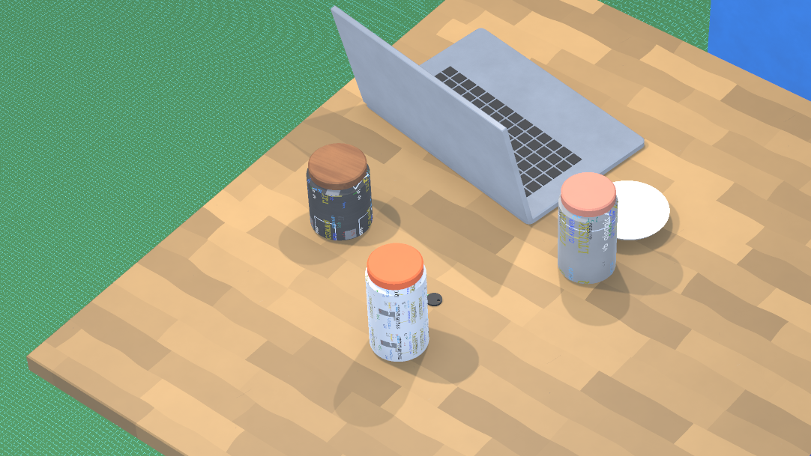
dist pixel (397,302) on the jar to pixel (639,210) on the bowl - 0.43 meters
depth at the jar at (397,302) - 3.05 meters
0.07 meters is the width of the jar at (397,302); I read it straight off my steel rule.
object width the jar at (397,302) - 0.07 meters
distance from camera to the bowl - 3.14 meters
